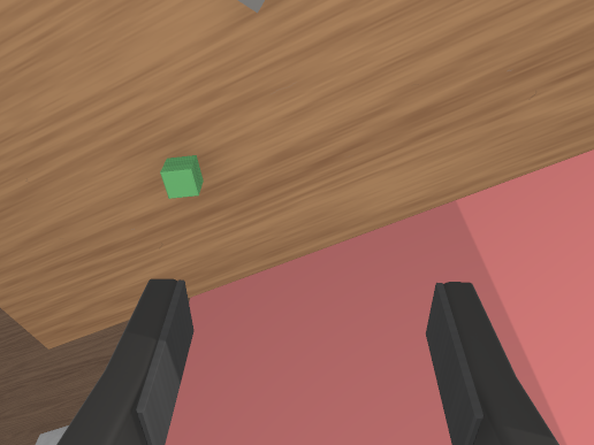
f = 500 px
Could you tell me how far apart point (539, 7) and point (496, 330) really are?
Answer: About 15.8 inches.
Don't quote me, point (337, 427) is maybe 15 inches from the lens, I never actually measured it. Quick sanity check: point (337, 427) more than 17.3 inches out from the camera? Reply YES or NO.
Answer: YES.
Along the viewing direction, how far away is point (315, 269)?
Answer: About 34.9 inches.
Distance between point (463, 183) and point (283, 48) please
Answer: About 8.4 inches.
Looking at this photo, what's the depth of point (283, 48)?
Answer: About 15.8 inches.
